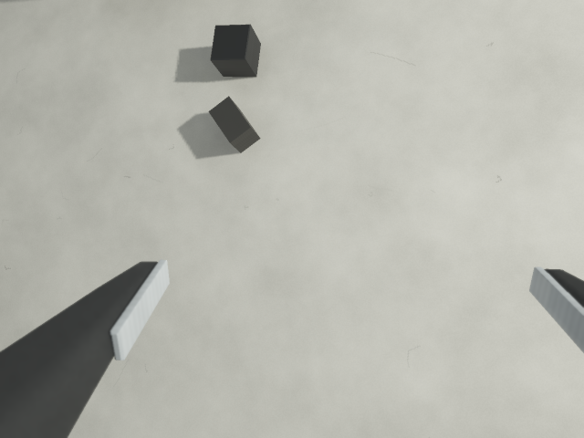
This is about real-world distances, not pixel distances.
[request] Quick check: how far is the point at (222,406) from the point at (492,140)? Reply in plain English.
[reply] approx 25.3 cm
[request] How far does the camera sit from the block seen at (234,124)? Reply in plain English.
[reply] Approximately 31.5 cm.
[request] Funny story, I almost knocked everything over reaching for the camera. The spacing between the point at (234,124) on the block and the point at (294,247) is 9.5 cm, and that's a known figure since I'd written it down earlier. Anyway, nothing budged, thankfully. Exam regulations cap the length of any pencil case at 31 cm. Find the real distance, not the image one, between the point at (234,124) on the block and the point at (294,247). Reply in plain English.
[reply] That's given as 9.5 cm.
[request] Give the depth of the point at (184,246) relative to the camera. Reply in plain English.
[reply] Depth: 33.3 cm.
